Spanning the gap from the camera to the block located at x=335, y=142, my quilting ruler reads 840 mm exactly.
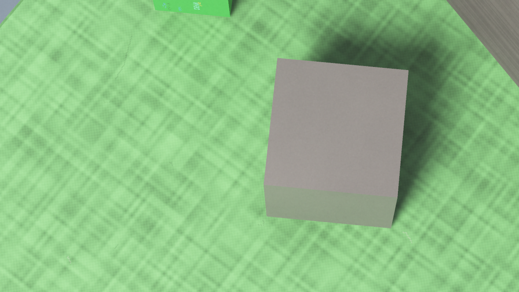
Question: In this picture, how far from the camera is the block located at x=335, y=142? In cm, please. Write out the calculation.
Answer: Depth ≈ 84.0 cm (from the question)
So the depth is 84.0 cm.
